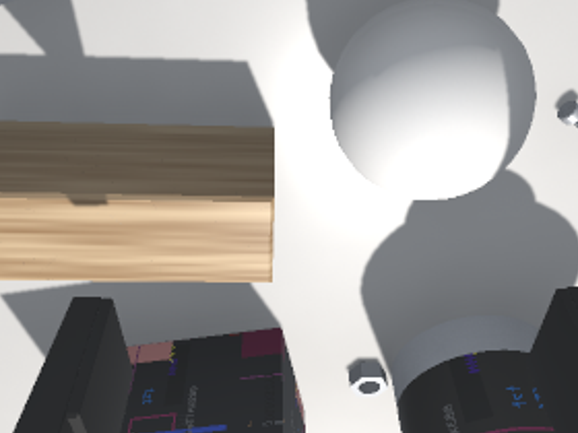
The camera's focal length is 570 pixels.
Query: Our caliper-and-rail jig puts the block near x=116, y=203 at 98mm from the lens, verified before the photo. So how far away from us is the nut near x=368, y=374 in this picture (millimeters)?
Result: 167mm
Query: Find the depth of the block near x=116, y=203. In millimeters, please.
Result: 98mm
